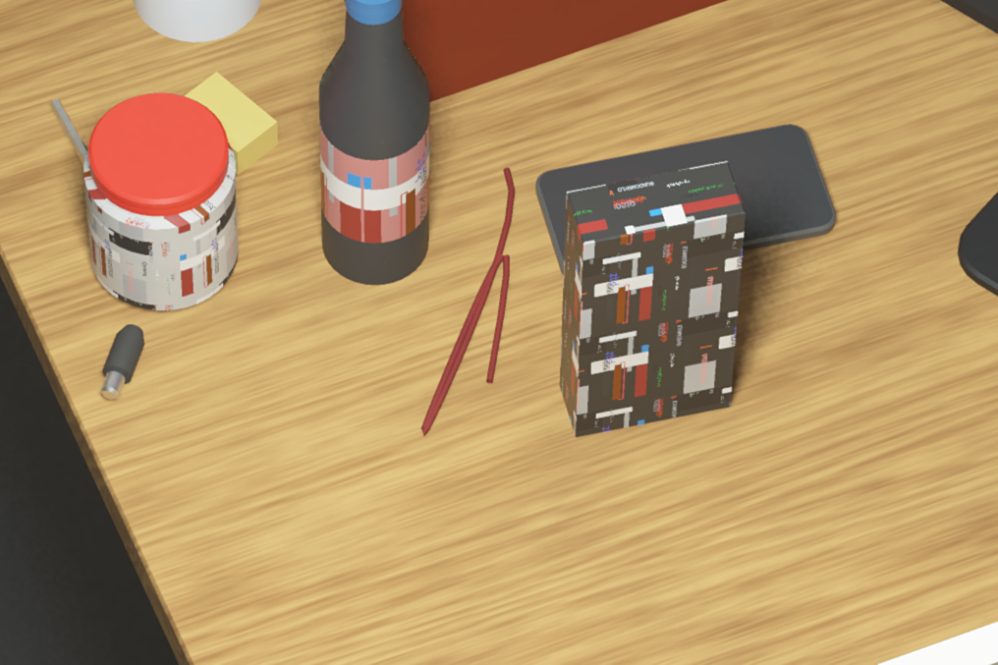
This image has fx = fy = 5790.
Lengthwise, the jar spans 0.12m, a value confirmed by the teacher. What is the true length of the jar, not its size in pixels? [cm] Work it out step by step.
Physical size ~ 12.0 cm (as stated)
There's nothing to calculate: the length is 12.0 cm.
